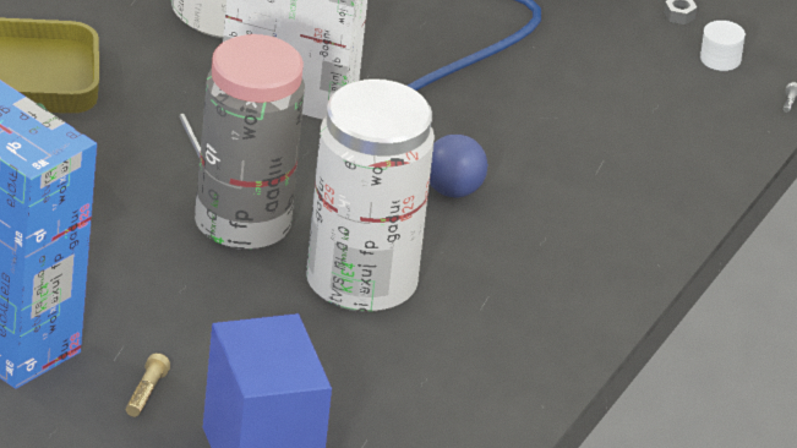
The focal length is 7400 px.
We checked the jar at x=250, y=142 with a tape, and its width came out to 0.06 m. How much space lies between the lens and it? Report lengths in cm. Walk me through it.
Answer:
Actual size = 6.0 cm (your figure)
Edge pixels: (202, 137), (297, 146)
Apparent size = √((297 - 202)² + (146 - 137)²) = 95 px
Depth = focal length × actual size / apparent size = 7400 × 6.0 / 95 = 467.4 cm
